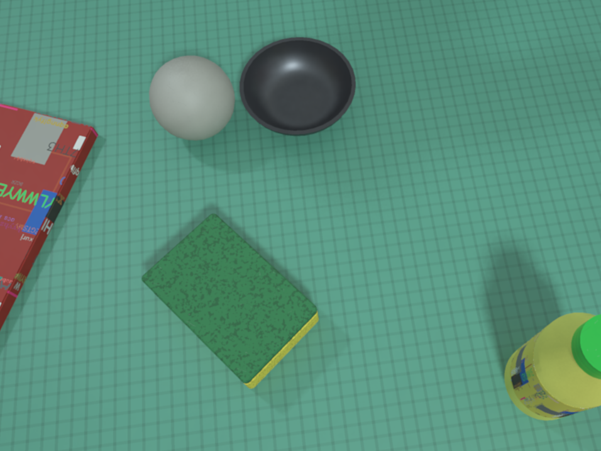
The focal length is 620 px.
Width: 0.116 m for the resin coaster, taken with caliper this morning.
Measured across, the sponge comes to 0.064 m.
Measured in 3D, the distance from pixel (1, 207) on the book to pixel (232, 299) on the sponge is 0.186 m.
